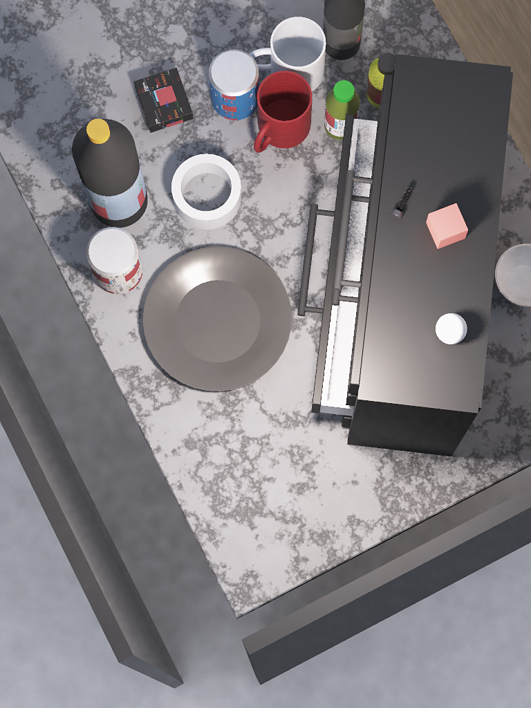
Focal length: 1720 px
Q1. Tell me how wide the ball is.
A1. 0.04 metres, roughly.

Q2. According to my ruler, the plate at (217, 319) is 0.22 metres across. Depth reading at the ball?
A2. It's 2.17 metres away.

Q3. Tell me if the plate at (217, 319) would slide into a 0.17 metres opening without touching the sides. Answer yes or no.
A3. No

